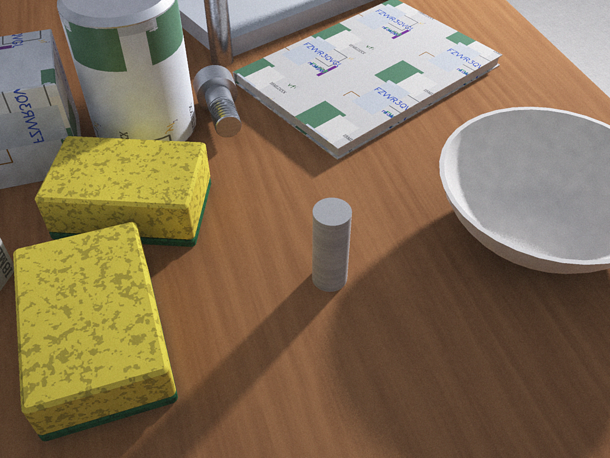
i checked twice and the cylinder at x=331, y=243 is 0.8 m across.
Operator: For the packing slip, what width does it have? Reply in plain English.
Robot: It looks closer to 0.8 inches, so I'd double-check that 0.8 m.
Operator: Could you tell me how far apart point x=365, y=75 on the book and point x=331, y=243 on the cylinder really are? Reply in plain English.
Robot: That's roughly 8.4 inches.
